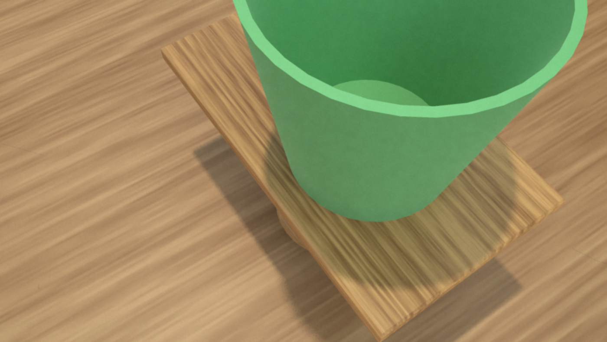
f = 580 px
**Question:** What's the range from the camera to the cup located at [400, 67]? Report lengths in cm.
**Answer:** 22 centimeters

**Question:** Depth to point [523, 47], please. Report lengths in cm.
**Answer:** 16.6 centimeters

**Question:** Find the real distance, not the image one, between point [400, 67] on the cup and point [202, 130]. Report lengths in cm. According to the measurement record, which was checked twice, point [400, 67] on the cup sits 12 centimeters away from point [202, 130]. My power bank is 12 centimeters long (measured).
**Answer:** 12 centimeters

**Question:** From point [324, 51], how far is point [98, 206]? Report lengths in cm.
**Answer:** 13.6 centimeters

